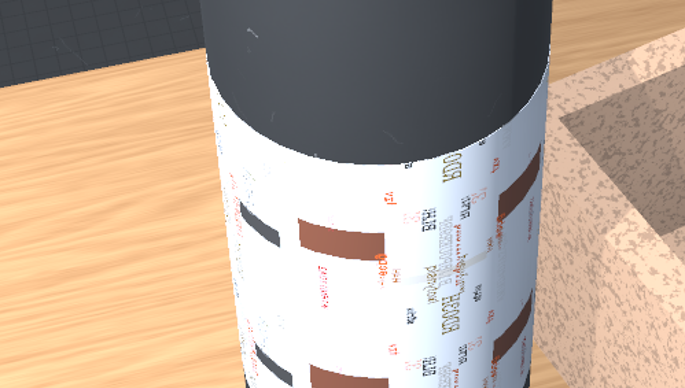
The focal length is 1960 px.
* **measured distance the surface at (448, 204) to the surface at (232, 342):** 16.1 cm
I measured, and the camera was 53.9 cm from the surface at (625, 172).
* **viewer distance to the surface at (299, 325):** 44.6 cm
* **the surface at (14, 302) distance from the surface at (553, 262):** 15.9 cm
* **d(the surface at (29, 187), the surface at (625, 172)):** 18.2 cm
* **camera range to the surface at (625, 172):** 53.9 cm
